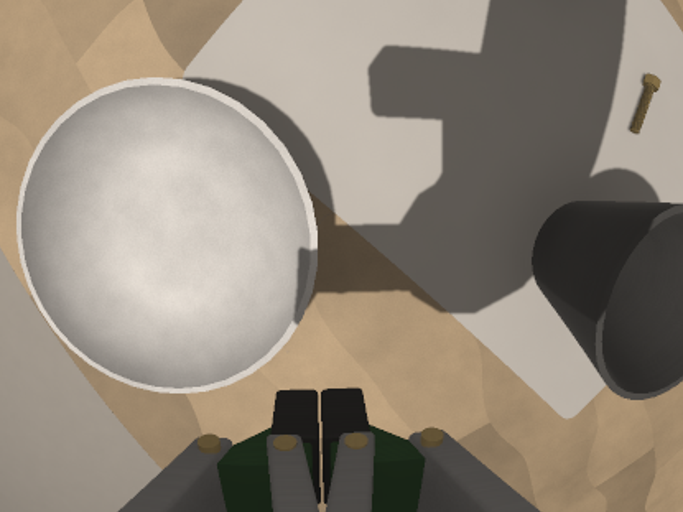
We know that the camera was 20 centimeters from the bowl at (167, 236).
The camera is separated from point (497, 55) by 19 centimeters.
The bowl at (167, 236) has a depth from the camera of 20 centimeters.
